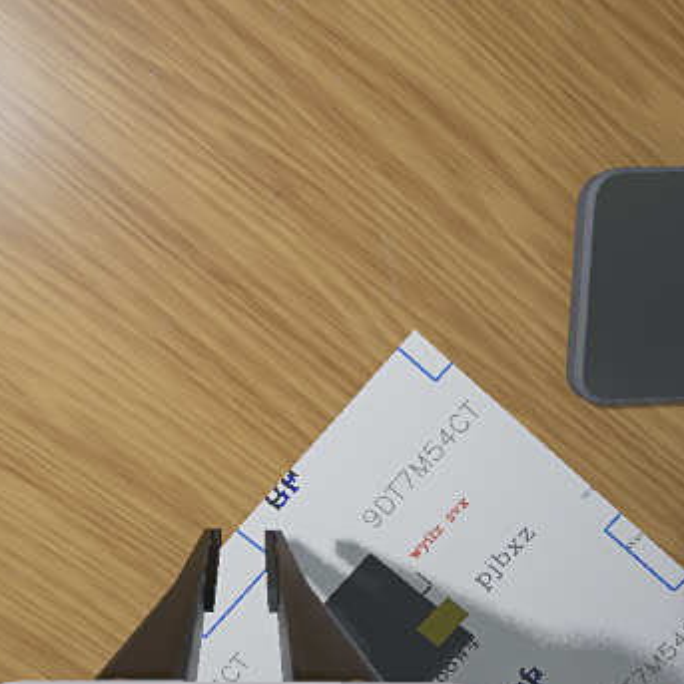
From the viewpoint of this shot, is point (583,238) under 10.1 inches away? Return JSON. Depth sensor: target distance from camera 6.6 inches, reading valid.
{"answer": true}

